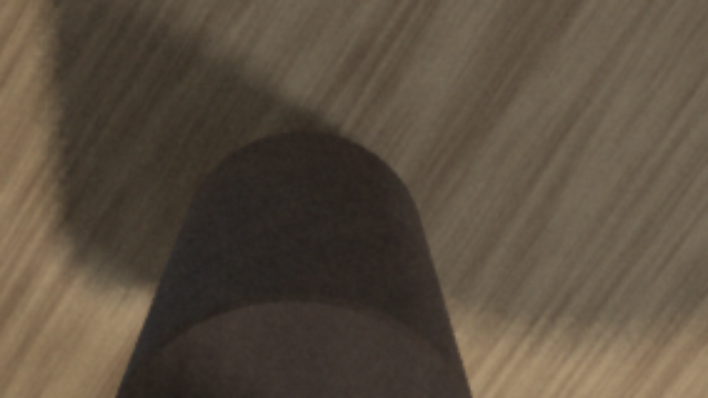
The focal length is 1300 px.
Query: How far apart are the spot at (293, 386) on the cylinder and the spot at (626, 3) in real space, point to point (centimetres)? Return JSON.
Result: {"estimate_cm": 9.1}
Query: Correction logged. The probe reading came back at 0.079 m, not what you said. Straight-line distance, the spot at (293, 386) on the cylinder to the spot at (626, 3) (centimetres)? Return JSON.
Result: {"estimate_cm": 7.9}
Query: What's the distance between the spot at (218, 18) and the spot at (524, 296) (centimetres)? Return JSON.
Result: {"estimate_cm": 5.2}
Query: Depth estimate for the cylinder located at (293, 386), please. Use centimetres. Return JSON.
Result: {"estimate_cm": 10}
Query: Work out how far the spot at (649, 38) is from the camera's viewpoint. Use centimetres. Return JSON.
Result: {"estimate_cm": 15.9}
